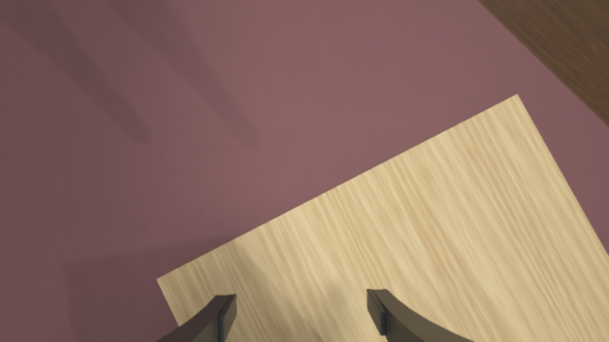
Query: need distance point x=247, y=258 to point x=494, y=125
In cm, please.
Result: Approximately 16.6 centimetres
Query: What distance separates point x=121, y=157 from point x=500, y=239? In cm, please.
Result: Approximately 23.3 centimetres
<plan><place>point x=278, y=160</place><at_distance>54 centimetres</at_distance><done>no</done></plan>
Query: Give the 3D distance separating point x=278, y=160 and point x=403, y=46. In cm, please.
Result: Approximately 10.2 centimetres
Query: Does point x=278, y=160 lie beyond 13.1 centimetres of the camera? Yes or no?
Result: Yes
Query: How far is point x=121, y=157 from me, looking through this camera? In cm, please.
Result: Approximately 19.1 centimetres
